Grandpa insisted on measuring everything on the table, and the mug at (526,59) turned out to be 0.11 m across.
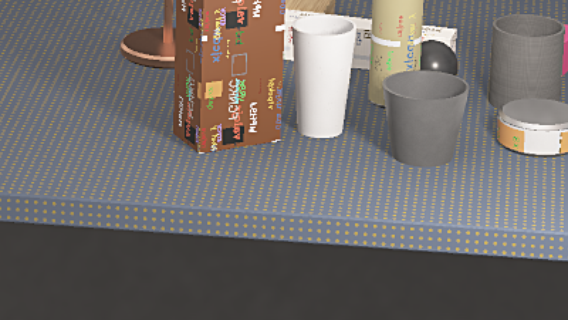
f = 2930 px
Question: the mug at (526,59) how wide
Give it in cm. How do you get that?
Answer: True size = 11.0 cm (as stated)
Answer: 11.0 cm
